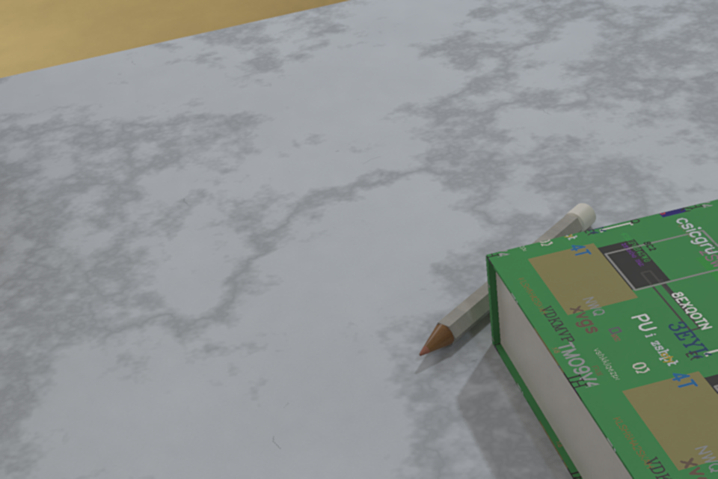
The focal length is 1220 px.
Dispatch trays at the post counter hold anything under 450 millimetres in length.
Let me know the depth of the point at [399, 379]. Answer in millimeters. Approximately 362 millimetres
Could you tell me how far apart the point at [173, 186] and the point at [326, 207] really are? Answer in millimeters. Approximately 68 millimetres
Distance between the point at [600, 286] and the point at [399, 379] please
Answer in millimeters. Approximately 68 millimetres
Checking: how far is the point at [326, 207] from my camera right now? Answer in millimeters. Approximately 454 millimetres
